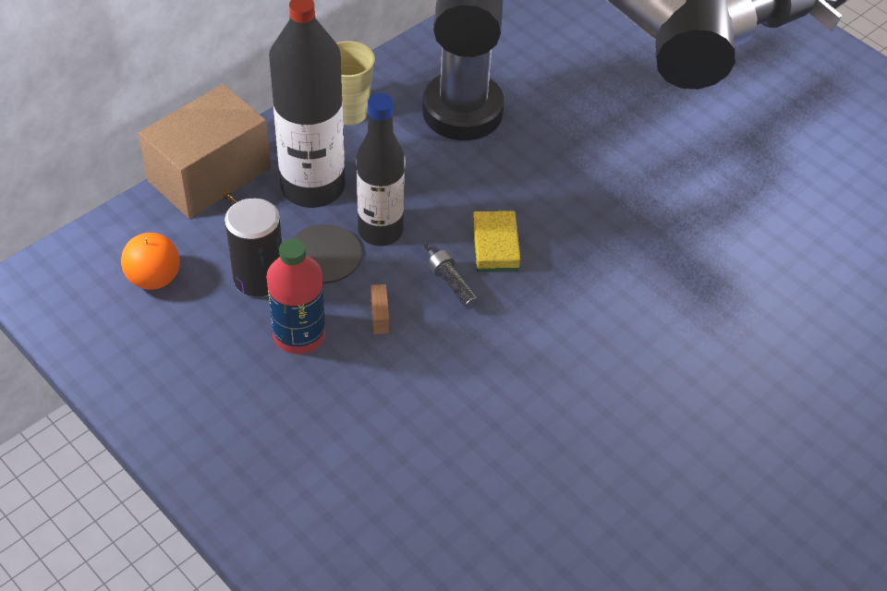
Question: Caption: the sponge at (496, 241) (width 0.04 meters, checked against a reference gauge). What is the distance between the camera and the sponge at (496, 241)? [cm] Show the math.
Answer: Actual size ≈ 4.0 cm (as stated)
Edge pixels: (474, 243), (517, 239)
Size in pixels = sqrt((517 - 474)^2 + (243 - 239)^2) = 43 px
Focal length ≈ 1340 px
Depth = focal length * actual size / size in pixels = 1340 * 4.0 / 43 = 124.7 cm
